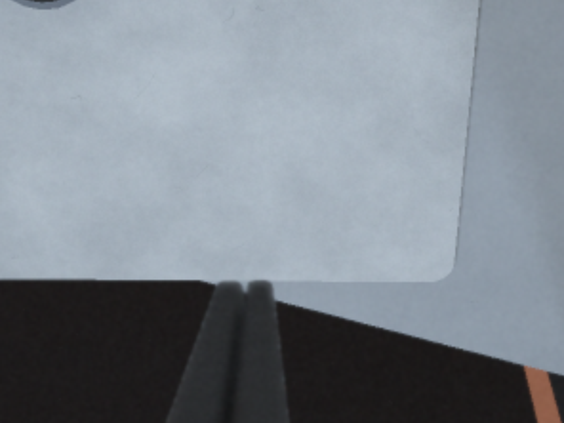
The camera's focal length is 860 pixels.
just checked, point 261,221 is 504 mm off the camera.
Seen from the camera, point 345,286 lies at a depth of 532 mm.
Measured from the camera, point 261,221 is 504 mm away.
